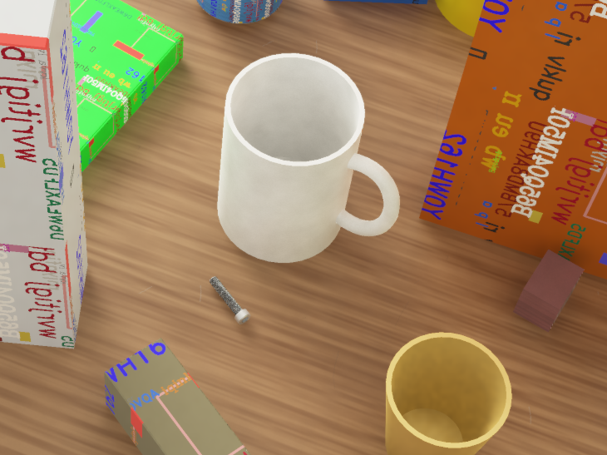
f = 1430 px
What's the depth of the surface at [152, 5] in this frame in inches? 40.4 inches.
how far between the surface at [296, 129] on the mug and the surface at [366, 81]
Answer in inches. 3.8 inches.
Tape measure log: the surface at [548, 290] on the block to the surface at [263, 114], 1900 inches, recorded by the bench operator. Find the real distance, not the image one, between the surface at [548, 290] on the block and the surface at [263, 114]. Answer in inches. It looks closer to 8.3 inches, so I'd double-check that 1900 inches.
